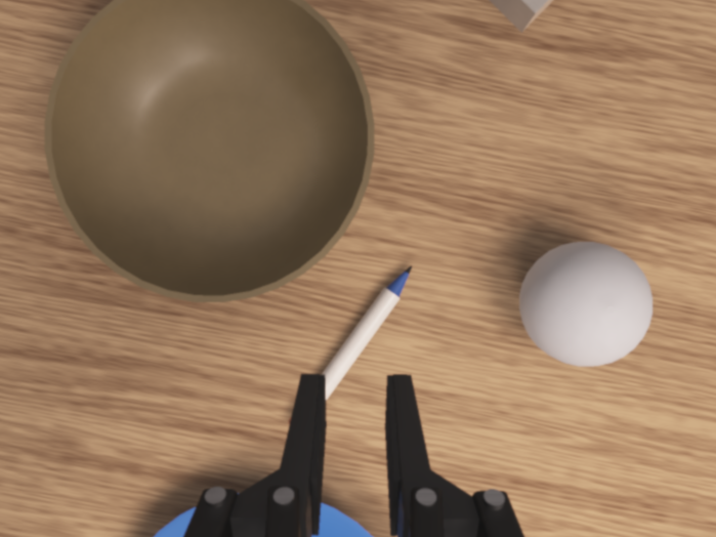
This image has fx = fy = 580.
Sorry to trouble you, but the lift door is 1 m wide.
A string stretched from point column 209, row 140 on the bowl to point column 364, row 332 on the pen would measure 0.12 m.
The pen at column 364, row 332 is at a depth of 0.28 m.
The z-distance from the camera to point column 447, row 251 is 0.29 m.
